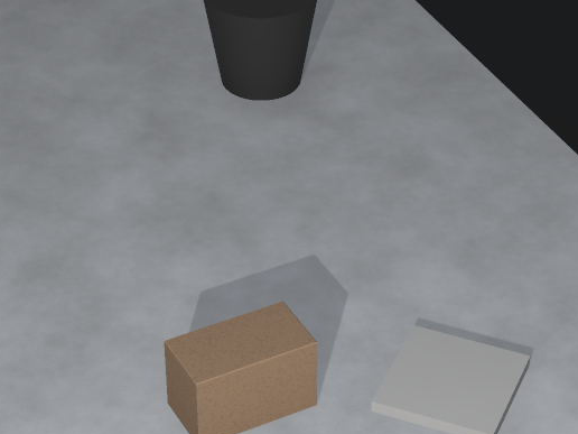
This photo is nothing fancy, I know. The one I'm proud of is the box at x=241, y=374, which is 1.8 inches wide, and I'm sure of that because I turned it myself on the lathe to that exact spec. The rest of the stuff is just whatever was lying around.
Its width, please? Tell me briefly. 1.8 inches wide.
